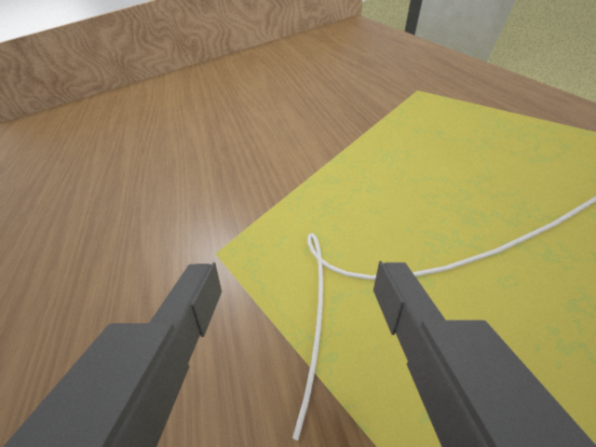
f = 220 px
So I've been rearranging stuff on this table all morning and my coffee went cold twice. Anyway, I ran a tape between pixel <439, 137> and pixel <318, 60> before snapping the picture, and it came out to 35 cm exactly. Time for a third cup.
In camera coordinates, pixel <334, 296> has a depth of 18.7 cm.
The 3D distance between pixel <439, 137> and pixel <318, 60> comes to 35 cm.
